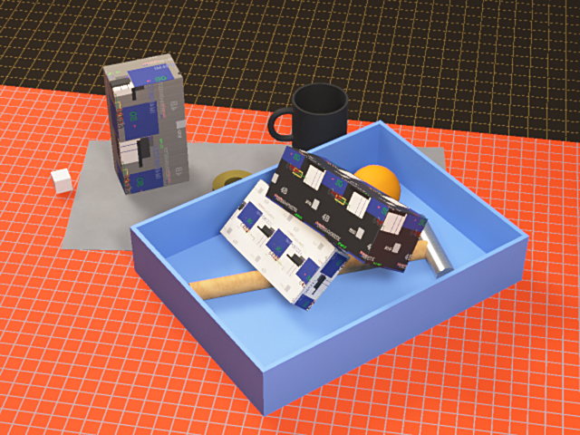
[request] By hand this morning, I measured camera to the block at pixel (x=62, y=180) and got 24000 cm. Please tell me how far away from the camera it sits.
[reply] It looks closer to 171 cm, so I'd double-check that 24000 cm.
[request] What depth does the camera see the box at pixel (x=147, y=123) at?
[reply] approx. 165 cm
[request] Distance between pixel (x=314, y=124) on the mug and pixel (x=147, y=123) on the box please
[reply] approx. 24 cm
